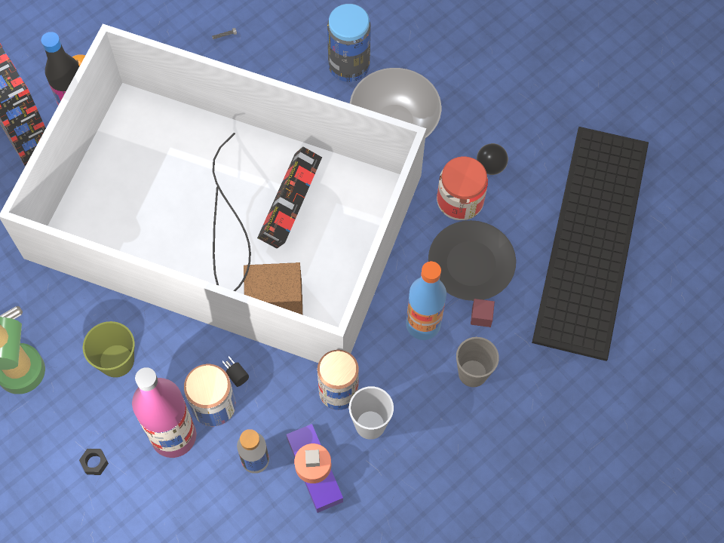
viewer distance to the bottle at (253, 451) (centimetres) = 192
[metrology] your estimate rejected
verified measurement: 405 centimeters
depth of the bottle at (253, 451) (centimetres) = 405
